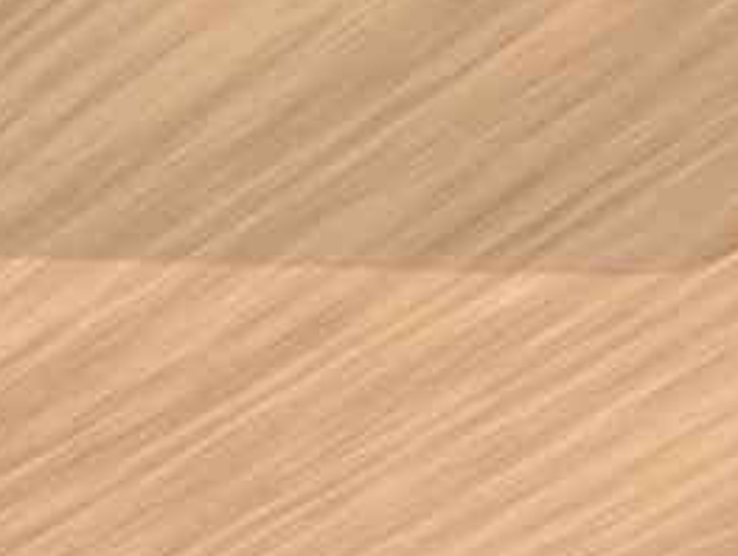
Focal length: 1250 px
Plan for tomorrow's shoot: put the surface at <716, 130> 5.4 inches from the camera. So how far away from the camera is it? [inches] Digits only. 4.6
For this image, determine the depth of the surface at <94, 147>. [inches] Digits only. 4.6
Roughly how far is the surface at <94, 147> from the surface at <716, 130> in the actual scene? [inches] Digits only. 2.3
